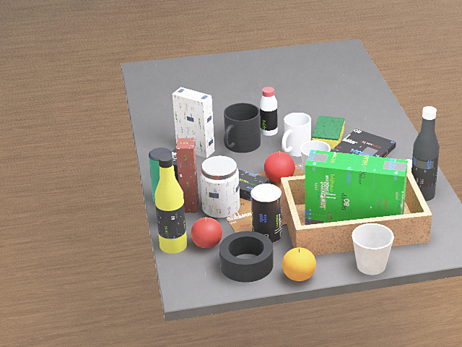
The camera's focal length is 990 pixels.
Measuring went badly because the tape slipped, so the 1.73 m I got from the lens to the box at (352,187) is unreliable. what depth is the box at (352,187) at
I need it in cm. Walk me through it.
Real size ~ 14.5 cm
Opposite edges: (355, 219), (356, 155)
Size in the image = sqrt((356 - 355)**2 + (219 - 155)**2) = 64 px
Depth = focal length * real size / size in the image = 990 * 14.5 / 64 = 224.3 cm
